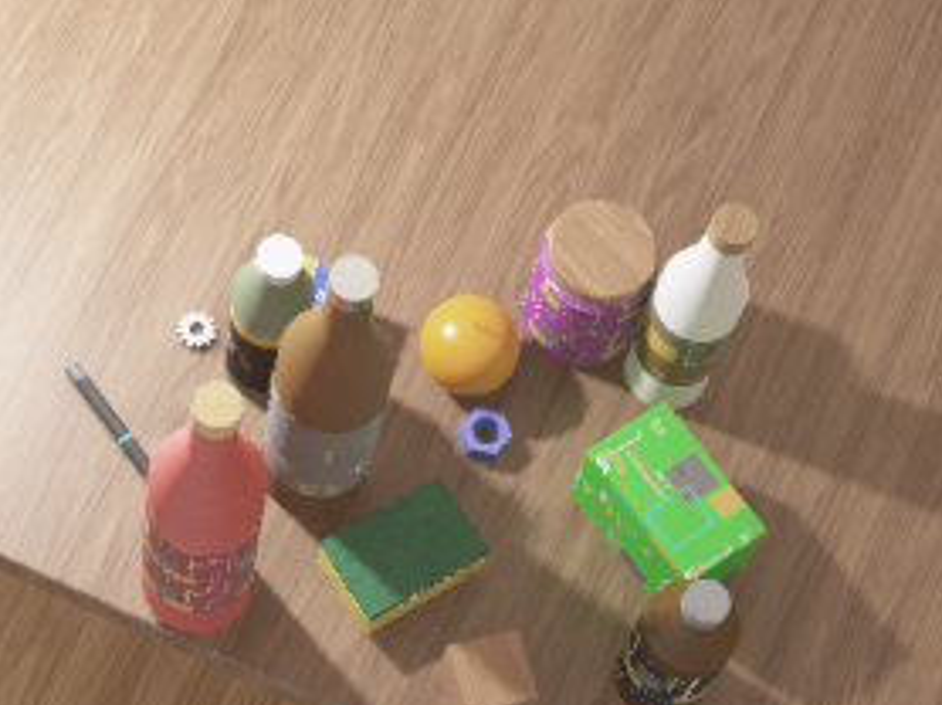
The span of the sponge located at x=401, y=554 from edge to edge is 0.07 m.
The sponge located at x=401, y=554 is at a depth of 2 m.
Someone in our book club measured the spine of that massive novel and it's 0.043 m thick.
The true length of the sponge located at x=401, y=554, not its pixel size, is 0.1 m.
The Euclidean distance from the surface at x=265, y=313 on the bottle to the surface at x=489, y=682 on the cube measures 0.29 m.
